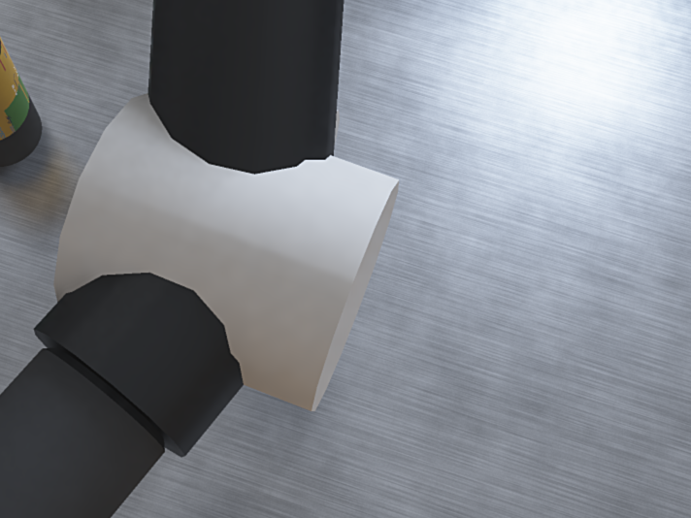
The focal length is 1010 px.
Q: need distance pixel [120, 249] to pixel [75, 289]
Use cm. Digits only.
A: 2.6
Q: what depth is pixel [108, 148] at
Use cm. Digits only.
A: 34.4
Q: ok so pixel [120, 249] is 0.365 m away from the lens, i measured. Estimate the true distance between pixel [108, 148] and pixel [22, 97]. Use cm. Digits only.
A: 43.5
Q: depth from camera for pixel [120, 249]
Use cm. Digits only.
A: 36.5
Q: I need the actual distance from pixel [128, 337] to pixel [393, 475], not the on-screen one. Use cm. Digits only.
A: 42.3
